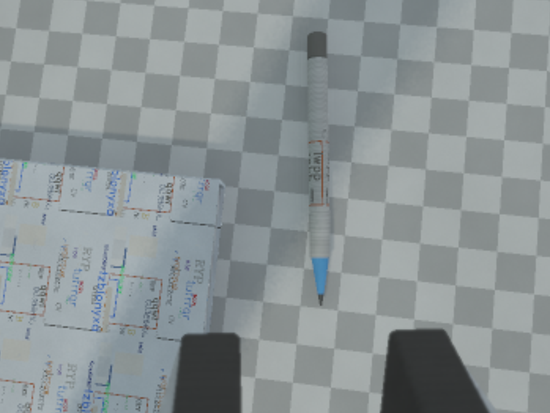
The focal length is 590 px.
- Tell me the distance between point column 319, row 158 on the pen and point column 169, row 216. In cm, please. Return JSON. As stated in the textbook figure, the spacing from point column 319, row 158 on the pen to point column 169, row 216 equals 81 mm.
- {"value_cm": 8.1}
